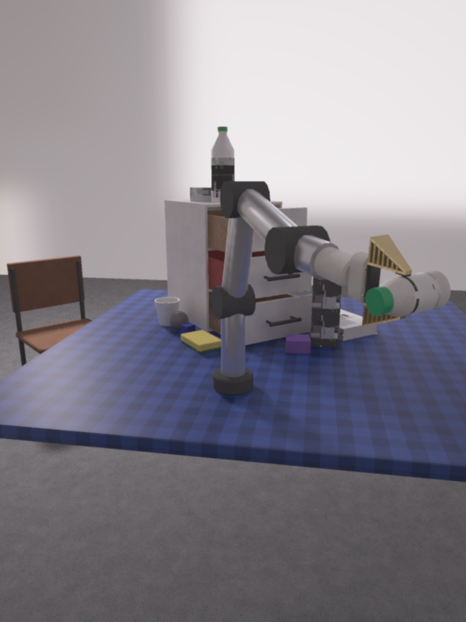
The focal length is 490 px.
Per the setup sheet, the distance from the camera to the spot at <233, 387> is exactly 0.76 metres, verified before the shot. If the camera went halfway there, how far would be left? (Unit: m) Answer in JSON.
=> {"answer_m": 0.38}
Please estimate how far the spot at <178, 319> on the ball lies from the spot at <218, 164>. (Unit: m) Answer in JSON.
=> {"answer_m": 0.34}
